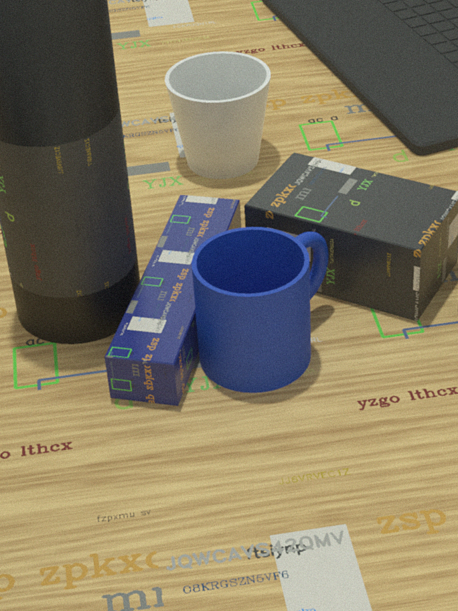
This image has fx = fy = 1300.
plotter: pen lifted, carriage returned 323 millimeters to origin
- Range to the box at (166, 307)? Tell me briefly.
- 845 millimeters.
